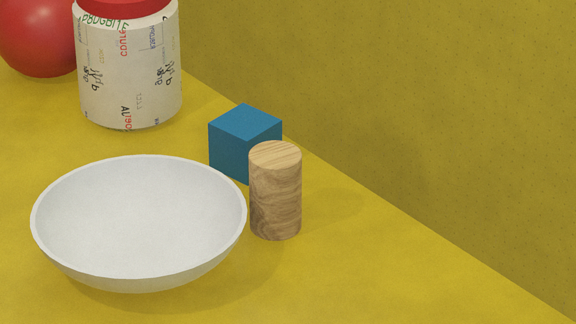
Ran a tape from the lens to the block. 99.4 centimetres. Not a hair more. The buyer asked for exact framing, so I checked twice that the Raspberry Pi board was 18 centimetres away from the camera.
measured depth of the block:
99.4 centimetres.
